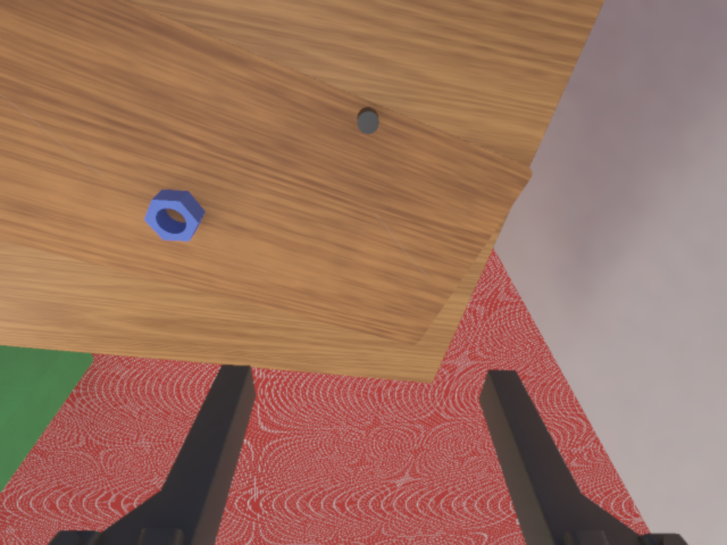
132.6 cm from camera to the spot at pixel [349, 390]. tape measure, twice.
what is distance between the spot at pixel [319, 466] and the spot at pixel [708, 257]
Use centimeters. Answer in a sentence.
I get 167 cm.
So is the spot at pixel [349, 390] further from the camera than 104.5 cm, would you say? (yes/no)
Yes.
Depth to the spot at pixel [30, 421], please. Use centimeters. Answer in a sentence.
It's 94.5 cm away.
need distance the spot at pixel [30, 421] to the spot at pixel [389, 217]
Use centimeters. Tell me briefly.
Straight line: 116.7 cm.
